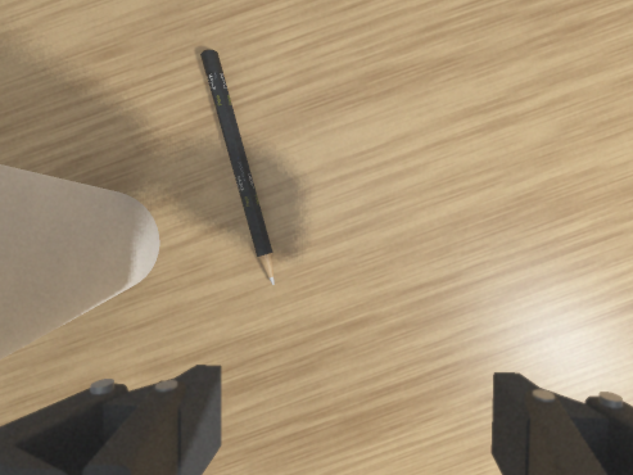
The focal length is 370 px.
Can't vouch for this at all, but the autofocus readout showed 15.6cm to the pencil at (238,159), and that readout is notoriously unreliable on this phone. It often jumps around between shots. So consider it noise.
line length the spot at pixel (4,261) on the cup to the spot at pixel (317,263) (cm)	12.1
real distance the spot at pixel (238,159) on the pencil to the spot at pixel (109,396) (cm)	12.1
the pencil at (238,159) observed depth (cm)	18.9
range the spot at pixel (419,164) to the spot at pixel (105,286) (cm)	15
